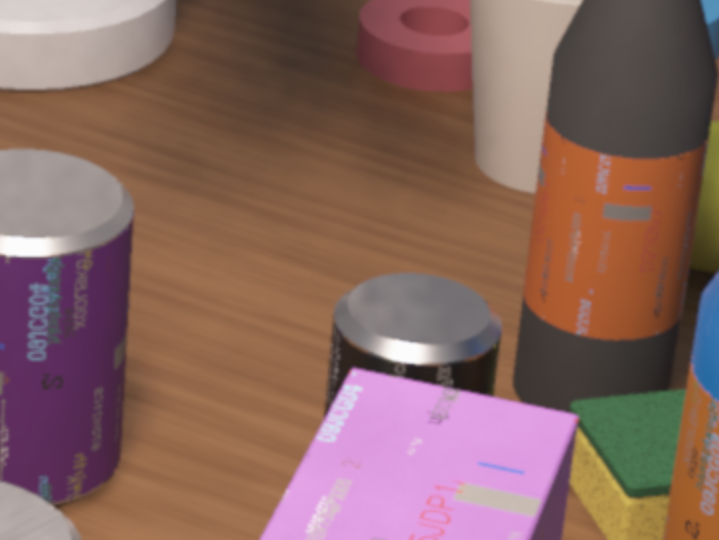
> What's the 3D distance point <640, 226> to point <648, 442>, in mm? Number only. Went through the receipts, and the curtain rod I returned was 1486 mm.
80
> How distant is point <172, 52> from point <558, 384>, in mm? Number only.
339
